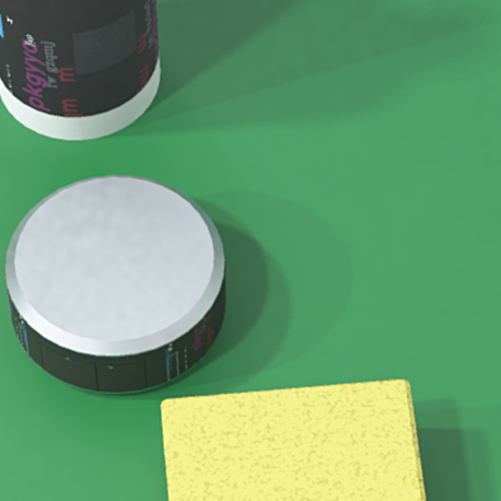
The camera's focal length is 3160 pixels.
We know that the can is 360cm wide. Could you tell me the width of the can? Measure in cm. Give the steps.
360cm can't be right, so I'll go by the picture.
Distance from the camera ≈ 121.7 cm
Edge pixels: (8, 288), (225, 280)
Size in pixels = √((225 - 8)² + (288 - 280)²) = 217 px
Actual size = distance from the camera · size in pixels / focal length = 121.7 · 217 / 3160 = 8.4 cm
